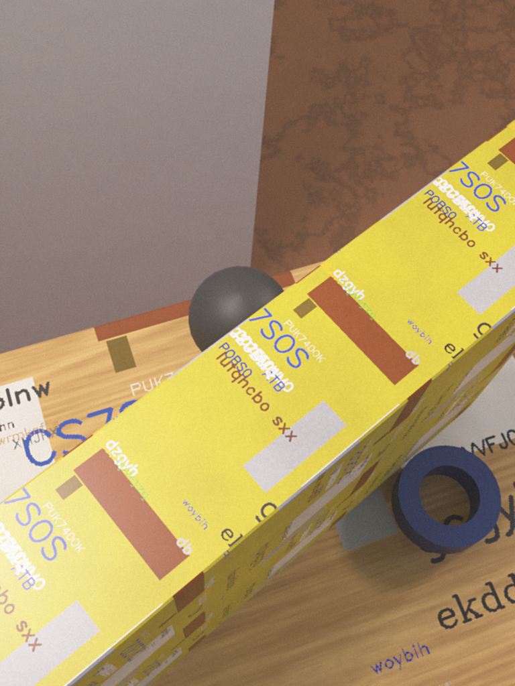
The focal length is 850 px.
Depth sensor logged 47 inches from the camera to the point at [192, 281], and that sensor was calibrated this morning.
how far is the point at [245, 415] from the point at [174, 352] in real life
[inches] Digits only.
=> 9.1
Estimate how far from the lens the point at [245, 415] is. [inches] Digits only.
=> 10.4
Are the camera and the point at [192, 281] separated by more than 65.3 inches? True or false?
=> false
